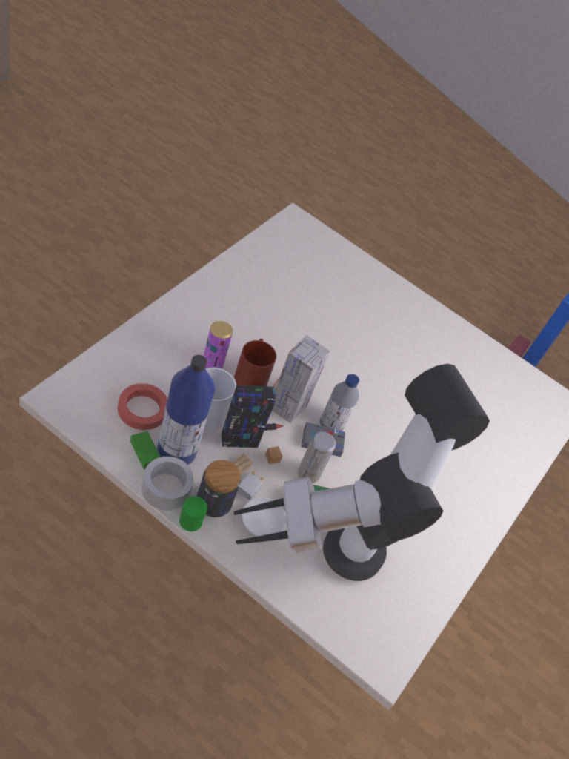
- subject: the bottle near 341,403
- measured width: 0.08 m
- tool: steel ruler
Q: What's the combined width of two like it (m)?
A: 0.16 m.
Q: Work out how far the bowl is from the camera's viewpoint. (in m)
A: About 2.53 m.
